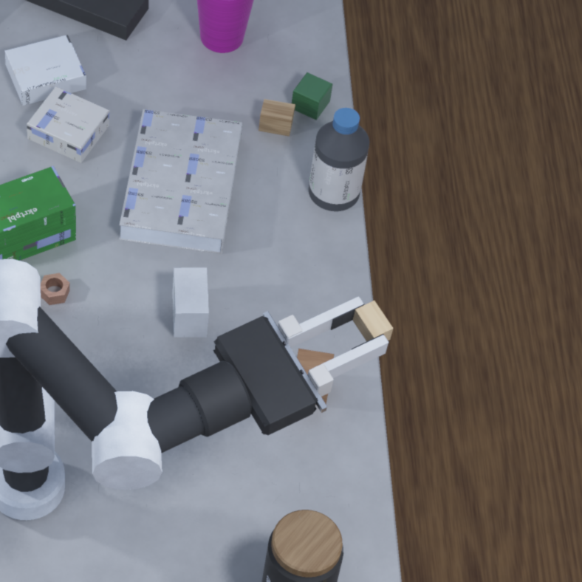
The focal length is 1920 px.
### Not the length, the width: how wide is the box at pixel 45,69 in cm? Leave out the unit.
9

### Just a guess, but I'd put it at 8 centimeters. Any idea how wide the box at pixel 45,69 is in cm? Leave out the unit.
9

